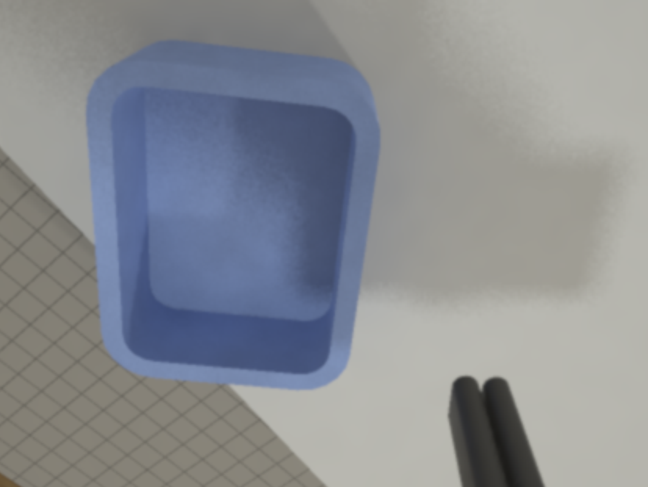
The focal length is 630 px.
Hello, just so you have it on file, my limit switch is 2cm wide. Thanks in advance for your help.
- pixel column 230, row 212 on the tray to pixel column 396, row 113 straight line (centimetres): 6.6
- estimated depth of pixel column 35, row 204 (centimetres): 22.3
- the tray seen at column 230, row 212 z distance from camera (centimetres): 21.9
